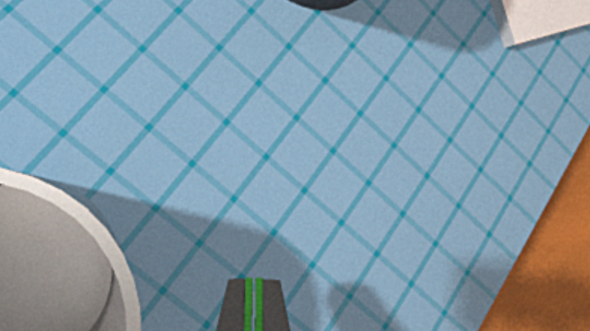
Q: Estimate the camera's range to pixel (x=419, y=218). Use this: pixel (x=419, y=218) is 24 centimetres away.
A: 24 centimetres
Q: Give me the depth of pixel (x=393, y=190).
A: 23.5 centimetres
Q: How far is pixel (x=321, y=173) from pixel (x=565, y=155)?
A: 14.6 centimetres
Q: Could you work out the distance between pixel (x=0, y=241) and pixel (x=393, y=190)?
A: 16.5 centimetres
